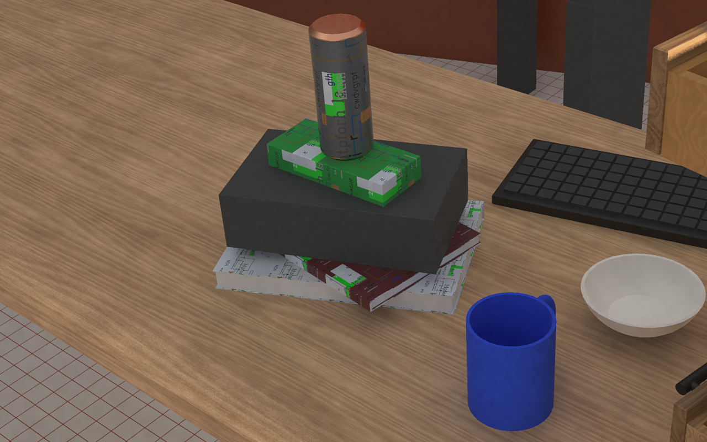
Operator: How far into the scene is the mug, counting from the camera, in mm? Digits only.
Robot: 942
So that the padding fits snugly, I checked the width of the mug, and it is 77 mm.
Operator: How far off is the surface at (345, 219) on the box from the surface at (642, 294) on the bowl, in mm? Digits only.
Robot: 314
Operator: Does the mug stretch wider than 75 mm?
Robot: yes
